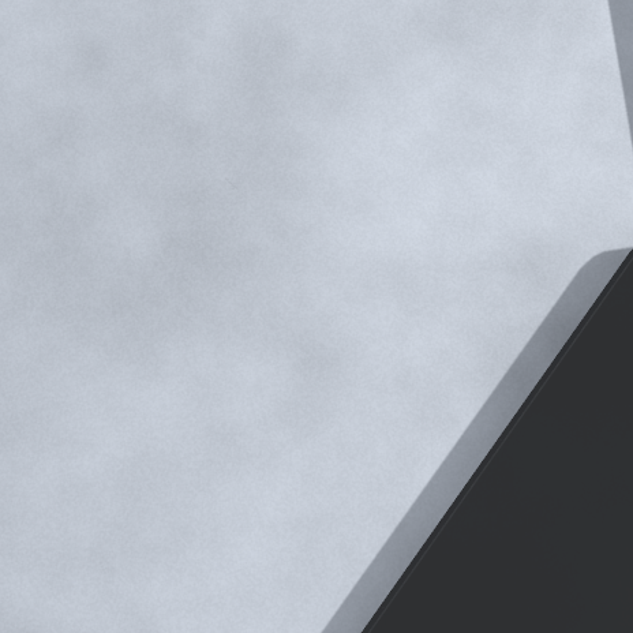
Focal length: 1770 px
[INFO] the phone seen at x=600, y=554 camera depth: 46.2 cm
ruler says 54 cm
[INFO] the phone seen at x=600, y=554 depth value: 54 cm
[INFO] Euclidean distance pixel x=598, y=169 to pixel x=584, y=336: 5.9 cm
